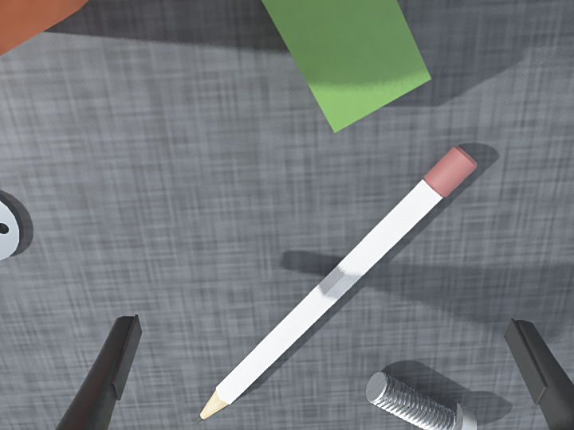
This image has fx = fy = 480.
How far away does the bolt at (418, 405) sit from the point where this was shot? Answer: 17.5 centimeters
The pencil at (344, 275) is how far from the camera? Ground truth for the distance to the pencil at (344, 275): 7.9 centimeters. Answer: 7.9 centimeters
